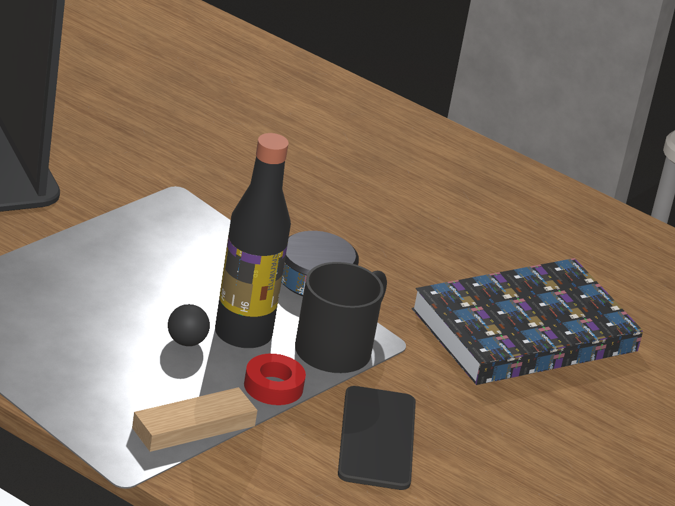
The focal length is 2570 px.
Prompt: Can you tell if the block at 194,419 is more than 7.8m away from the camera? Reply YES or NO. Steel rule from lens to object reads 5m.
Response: NO.

